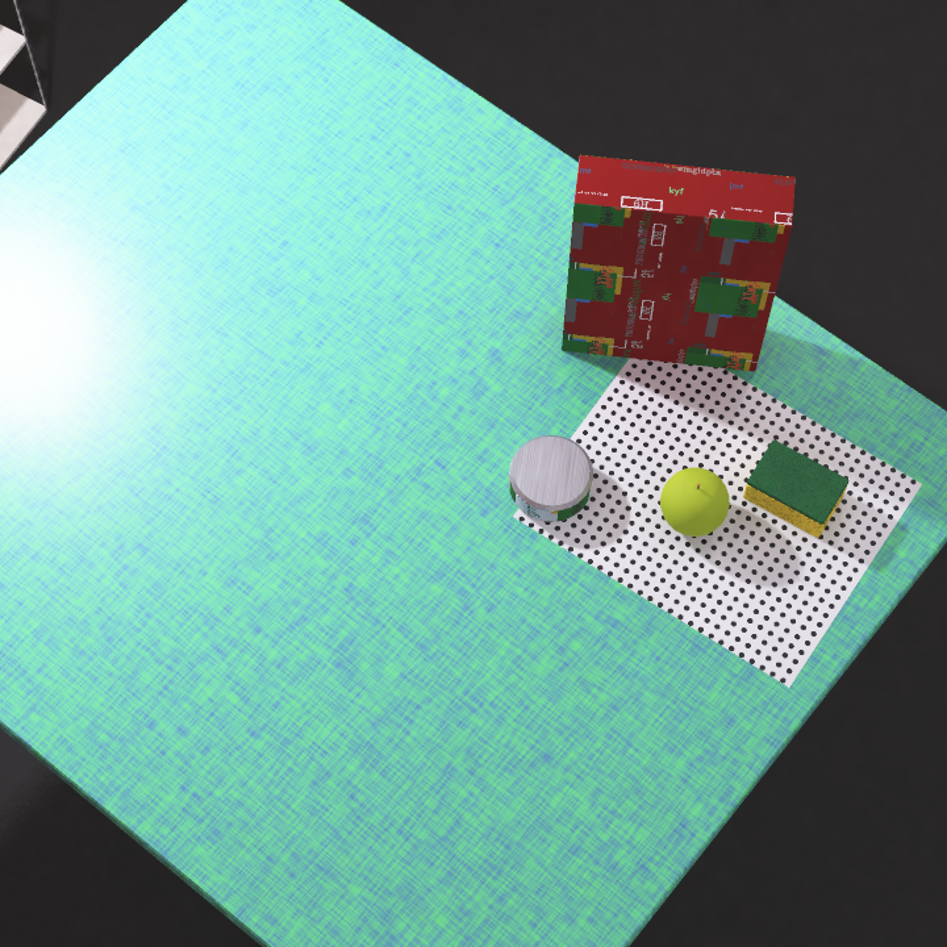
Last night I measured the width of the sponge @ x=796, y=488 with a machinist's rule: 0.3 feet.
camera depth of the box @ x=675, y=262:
7.2 feet
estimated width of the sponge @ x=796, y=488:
0.3 feet
